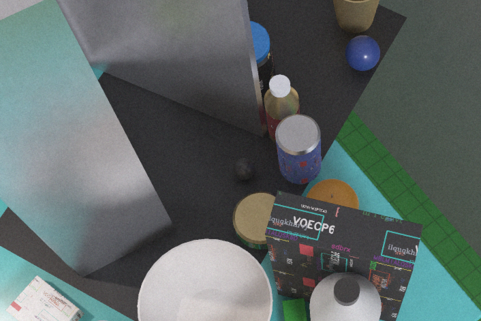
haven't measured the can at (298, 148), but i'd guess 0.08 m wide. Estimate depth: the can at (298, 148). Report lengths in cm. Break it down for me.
Real span ≈ 6.3 cm
Opposite edges: (277, 148), (320, 148)
Span in the image = 320 − 277 = 43 px
Focal length ≈ 860 px
Distance from the camera = focal length × real span / span in the image = 860 × 6.3 / 43 = 126.0 cm
